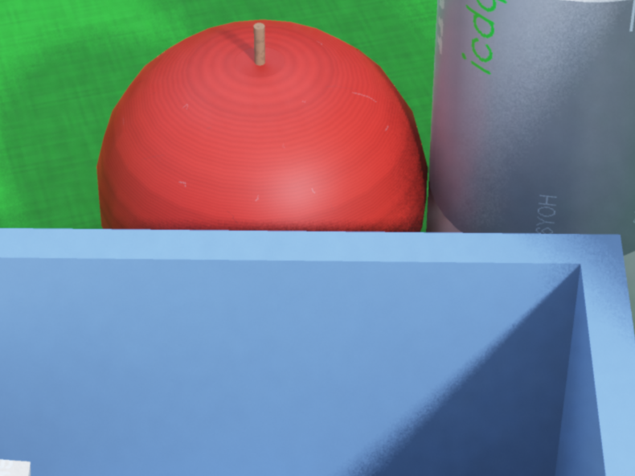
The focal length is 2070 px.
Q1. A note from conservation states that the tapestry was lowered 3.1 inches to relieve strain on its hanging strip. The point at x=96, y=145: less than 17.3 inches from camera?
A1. no

